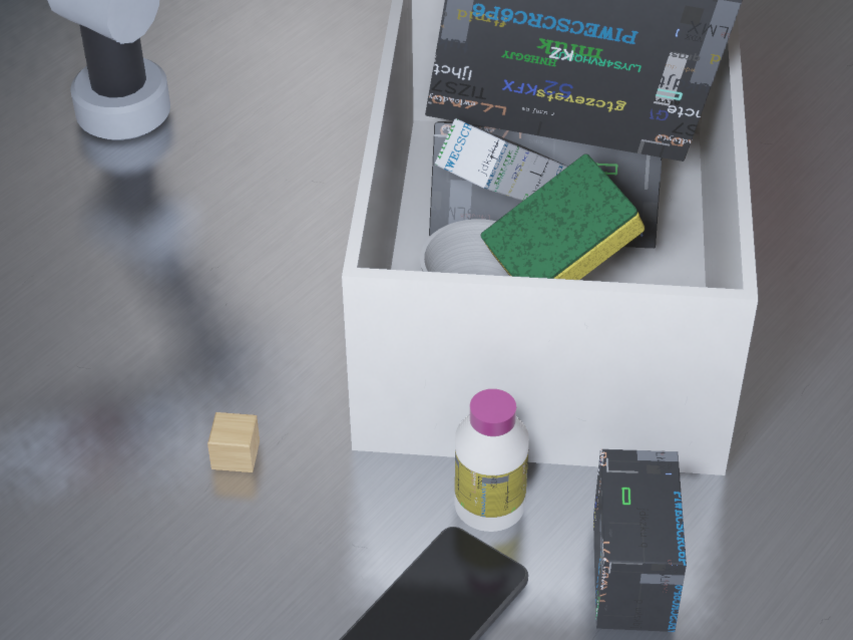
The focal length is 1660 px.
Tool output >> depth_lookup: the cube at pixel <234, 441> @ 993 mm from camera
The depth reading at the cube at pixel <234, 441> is 993 mm.
